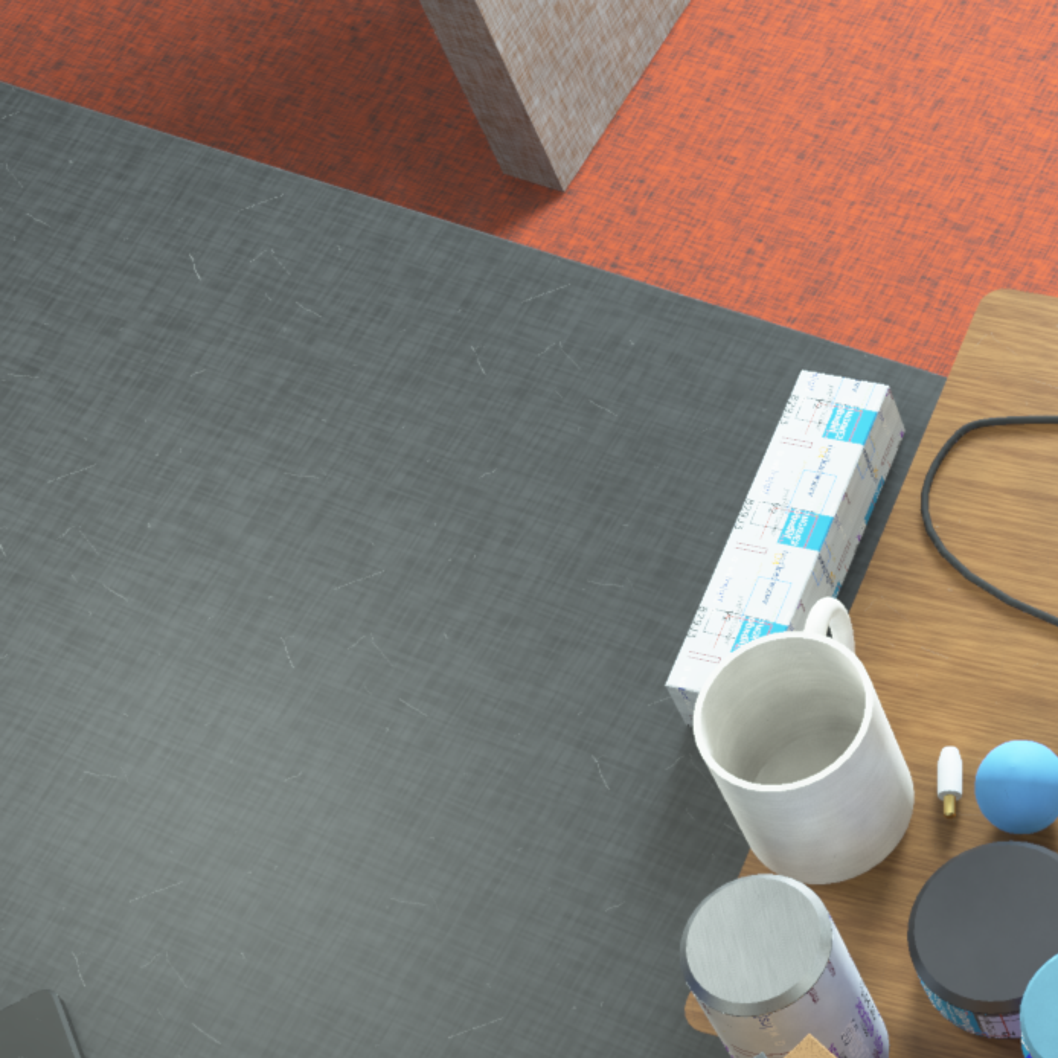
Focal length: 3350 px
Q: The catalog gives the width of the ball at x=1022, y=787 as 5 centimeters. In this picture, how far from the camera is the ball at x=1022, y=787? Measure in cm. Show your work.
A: Actual size ≈ 5.0 cm (from the question)
Endpoints: (989, 820), (1054, 755)
Apparent size = √((1054 − 989)² + (820 − 755)²) = 92 px
Distance = focal length × actual size / apparent size = 3350 × 5.0 / 92 = 182.1 cm
